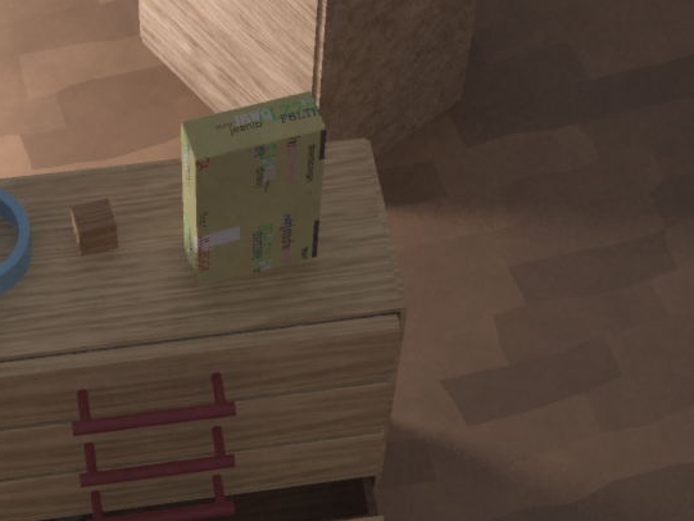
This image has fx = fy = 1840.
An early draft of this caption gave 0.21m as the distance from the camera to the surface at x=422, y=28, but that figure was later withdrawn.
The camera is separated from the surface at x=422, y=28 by 1.84m.
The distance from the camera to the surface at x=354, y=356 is 1.39m.
